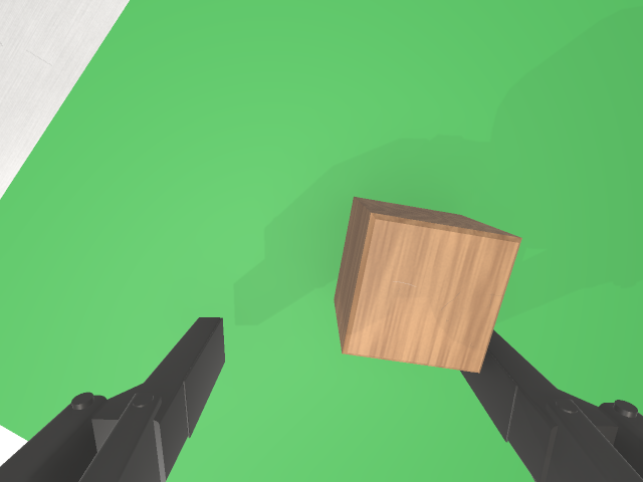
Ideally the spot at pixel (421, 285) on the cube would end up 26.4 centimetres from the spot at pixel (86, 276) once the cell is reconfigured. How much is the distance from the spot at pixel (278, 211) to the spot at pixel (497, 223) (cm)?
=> 9.4 cm
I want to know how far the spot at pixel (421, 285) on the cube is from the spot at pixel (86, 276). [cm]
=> 14 cm
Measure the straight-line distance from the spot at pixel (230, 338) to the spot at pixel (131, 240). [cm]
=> 6.1 cm
